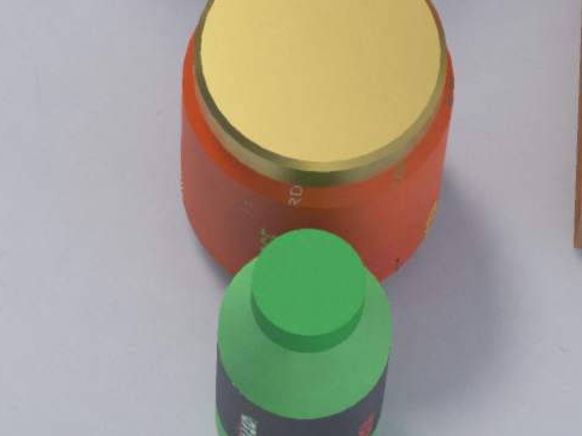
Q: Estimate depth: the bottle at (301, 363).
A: 119.1 cm
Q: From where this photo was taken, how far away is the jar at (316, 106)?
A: 120.8 cm
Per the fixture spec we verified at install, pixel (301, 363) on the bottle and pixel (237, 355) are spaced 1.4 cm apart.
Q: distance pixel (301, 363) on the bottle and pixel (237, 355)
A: 1.4 cm
